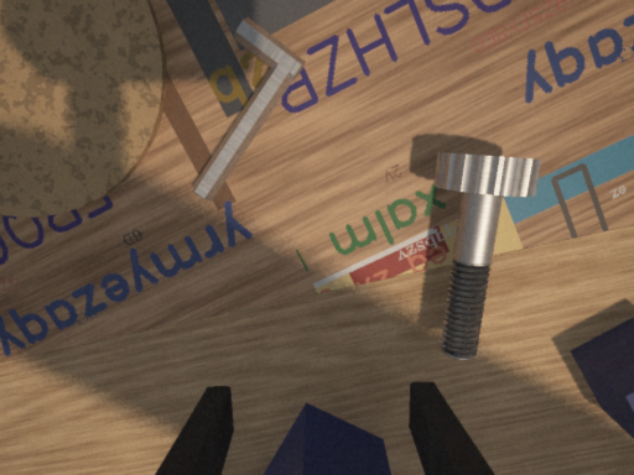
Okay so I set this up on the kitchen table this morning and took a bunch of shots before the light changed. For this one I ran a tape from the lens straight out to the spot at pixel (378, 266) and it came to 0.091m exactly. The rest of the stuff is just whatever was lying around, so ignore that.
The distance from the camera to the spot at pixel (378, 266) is 0.091m.
